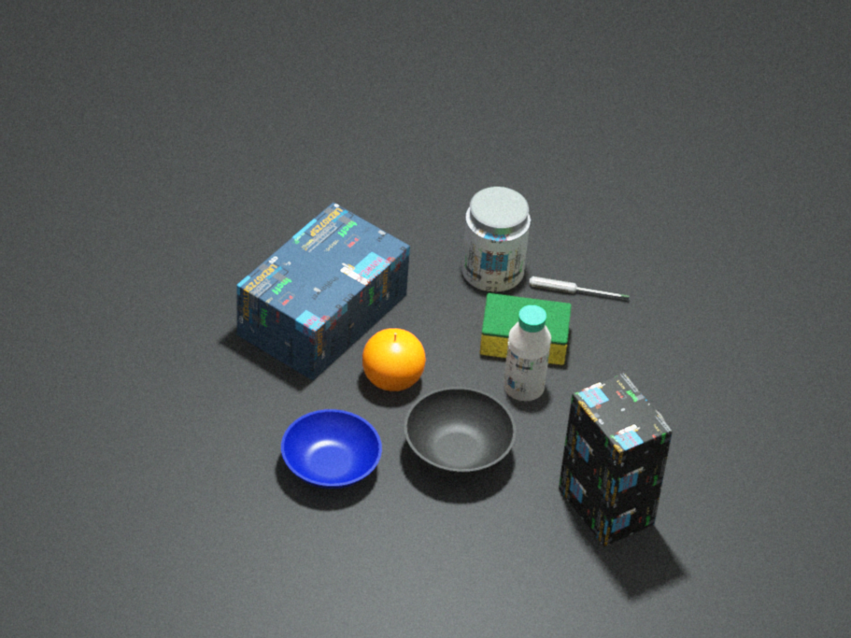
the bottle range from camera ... 2.81 meters.
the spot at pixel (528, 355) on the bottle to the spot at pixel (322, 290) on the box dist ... 0.25 meters.
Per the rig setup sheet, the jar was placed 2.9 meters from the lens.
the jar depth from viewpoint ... 2.9 meters.
